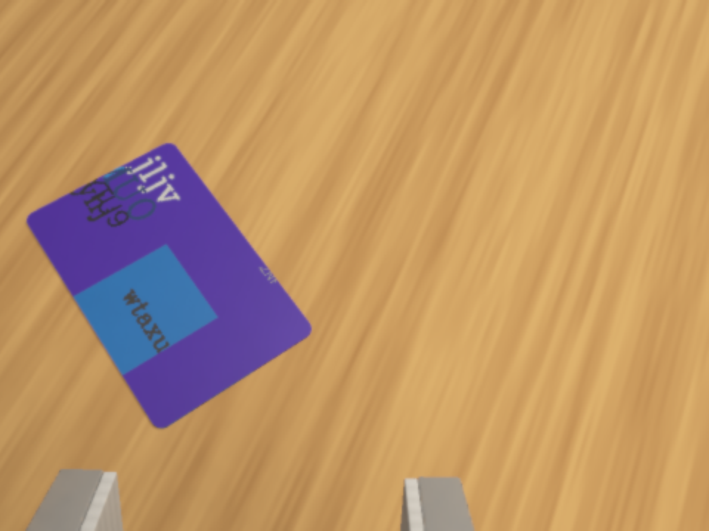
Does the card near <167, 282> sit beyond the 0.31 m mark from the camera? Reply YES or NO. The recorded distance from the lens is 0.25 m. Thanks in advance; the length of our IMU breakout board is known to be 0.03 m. NO
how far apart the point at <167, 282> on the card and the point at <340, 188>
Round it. It comes to 0.06 m.
